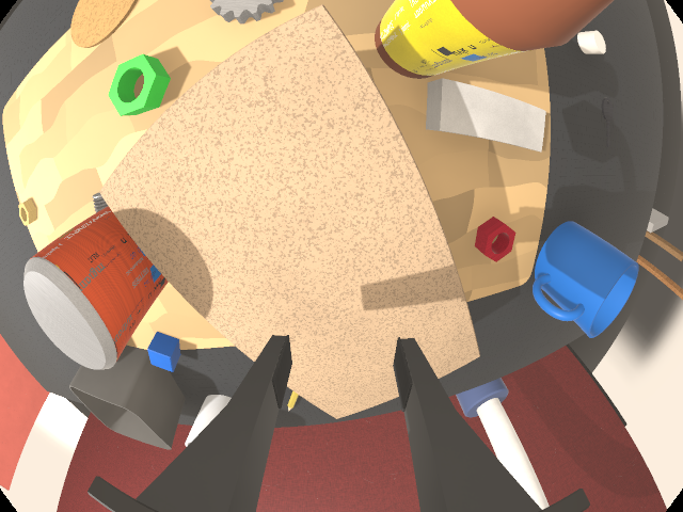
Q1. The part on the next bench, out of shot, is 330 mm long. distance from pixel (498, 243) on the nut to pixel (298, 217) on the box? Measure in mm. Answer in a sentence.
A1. Measured in 3D, the distance from pixel (498, 243) on the nut to pixel (298, 217) on the box is 191 mm.

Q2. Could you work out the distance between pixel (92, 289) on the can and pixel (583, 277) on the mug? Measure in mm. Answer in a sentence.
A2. A string stretched from pixel (92, 289) on the can to pixel (583, 277) on the mug would measure 337 mm.

